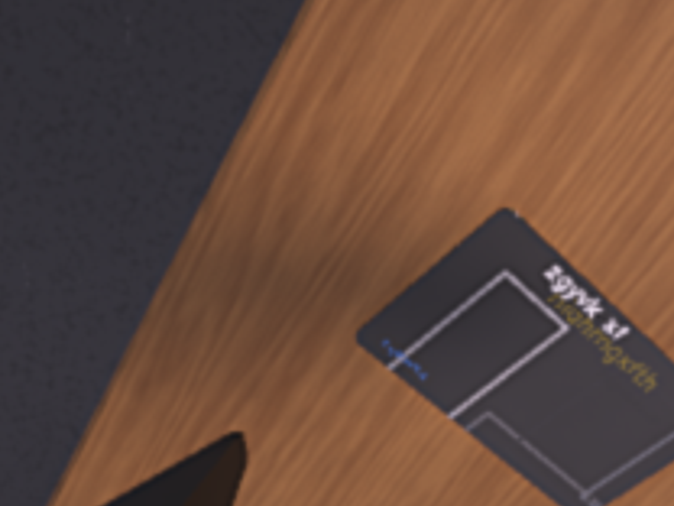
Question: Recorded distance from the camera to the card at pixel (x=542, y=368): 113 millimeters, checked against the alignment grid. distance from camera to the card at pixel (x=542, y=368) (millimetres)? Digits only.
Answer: 113

